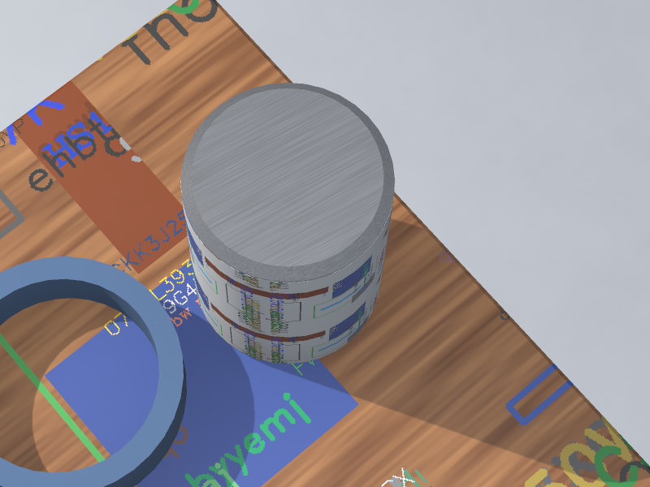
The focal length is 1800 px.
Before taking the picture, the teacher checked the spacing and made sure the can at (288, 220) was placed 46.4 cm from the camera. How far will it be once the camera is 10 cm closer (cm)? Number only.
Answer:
36.4
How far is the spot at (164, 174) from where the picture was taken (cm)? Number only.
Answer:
55.7
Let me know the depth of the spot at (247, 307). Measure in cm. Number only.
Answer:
48.9
